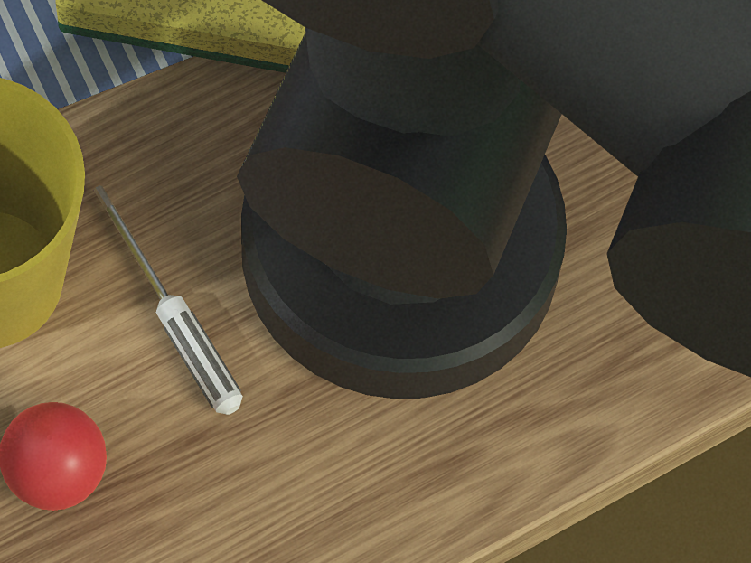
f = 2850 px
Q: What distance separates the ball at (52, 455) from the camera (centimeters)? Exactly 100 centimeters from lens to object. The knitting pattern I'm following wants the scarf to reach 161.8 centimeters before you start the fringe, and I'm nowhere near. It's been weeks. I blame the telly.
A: It's 100 centimeters away.
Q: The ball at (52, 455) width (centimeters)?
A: 3.8 centimeters wide.
